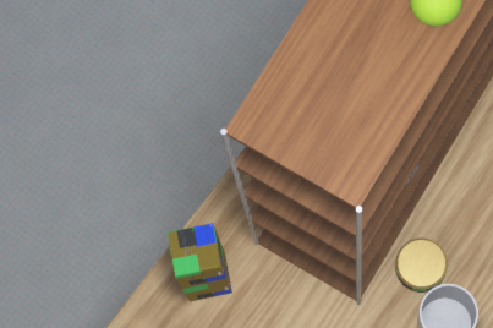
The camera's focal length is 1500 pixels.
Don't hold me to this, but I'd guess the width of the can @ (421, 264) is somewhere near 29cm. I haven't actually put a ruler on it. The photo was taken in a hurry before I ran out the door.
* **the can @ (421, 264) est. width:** 8cm
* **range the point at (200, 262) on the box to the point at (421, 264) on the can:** 38cm
